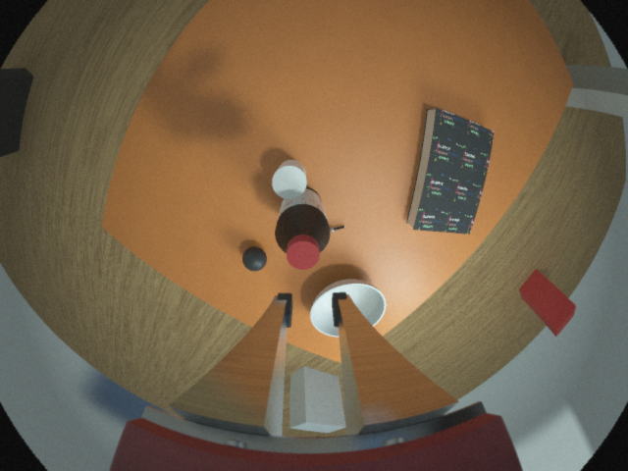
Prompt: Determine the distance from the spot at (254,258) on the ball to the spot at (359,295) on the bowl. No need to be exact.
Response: My estimate is 21 centimeters.

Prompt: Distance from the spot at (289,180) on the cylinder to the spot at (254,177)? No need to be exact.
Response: Close to 8 centimeters.

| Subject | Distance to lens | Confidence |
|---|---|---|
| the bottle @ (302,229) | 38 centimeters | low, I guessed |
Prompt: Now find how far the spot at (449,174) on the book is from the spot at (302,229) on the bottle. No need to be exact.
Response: 25 centimeters or so.

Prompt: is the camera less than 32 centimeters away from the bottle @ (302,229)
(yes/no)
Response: Yes.

